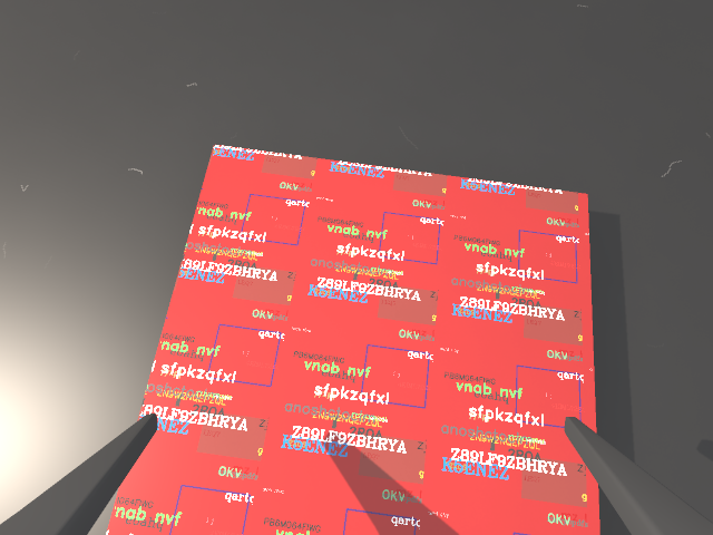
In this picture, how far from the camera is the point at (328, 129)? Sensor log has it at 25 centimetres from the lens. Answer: 25 centimetres
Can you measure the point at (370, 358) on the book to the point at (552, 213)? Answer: 9.7 centimetres
